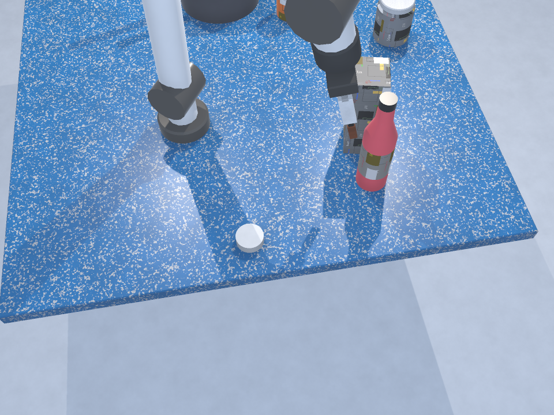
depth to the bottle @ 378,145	101.5cm
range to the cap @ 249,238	106.2cm
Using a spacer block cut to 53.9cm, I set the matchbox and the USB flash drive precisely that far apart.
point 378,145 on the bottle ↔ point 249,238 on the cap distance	28.2cm
